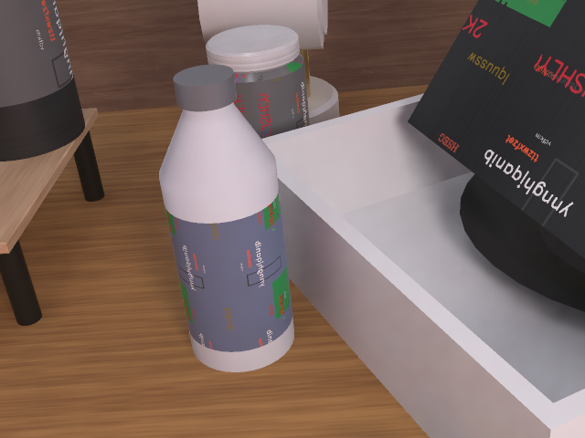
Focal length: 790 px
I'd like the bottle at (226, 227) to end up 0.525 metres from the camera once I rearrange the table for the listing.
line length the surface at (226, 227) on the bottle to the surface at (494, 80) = 0.202 metres.
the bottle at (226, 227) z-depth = 0.397 metres.
